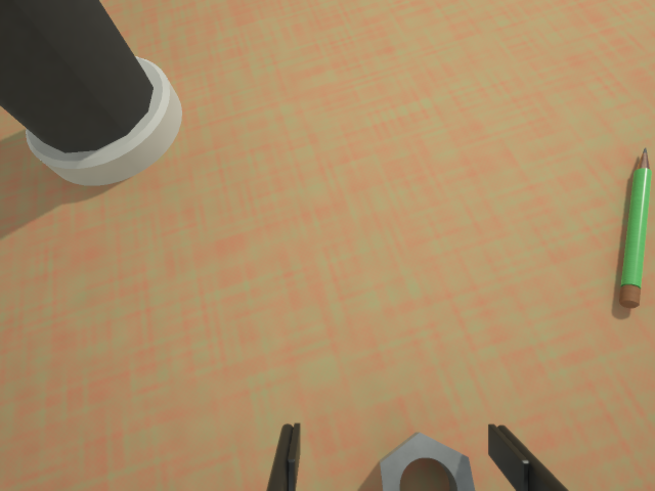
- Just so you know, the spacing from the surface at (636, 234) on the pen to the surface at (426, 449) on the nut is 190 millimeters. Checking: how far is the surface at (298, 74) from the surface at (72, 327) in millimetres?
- About 273 millimeters.
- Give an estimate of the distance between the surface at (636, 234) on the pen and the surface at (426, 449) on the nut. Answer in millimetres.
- 190 millimeters.
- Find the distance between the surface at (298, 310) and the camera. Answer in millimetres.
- About 264 millimeters.
